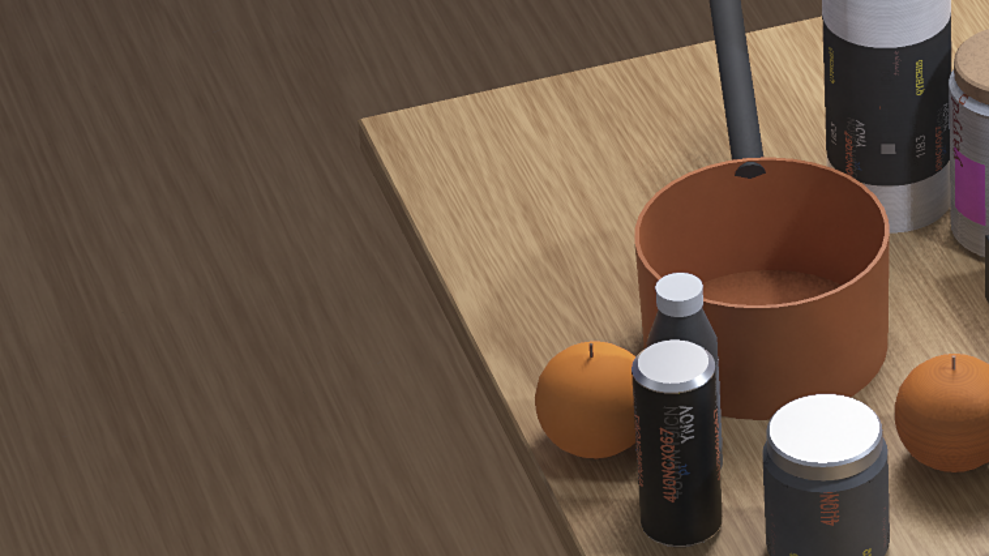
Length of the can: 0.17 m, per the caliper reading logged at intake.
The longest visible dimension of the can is 0.17 m.
